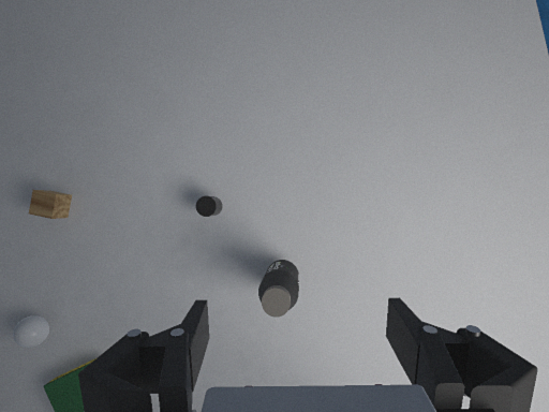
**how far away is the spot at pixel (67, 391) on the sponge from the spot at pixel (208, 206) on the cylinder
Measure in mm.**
333 mm.

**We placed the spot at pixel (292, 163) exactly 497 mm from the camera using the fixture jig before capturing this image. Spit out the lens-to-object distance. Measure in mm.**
497 mm.

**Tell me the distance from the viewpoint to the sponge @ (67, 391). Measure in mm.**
498 mm.

